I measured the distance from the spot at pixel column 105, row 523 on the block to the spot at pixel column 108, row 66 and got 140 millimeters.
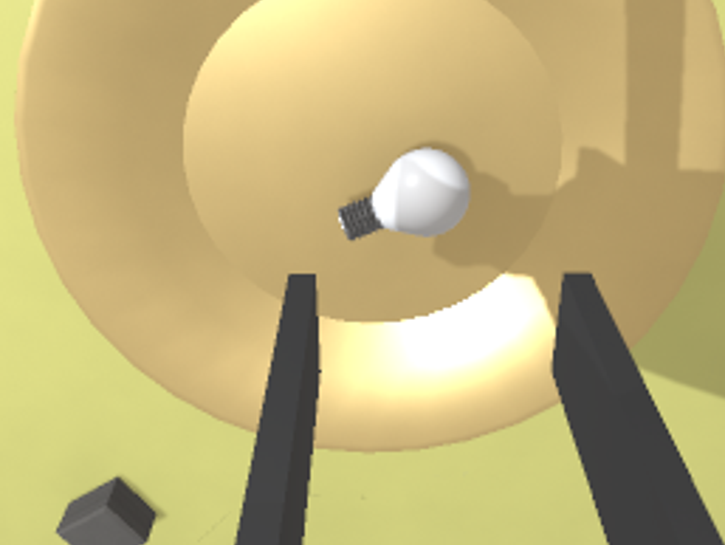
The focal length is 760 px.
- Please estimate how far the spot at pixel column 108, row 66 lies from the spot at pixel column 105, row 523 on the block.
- 140 millimeters.
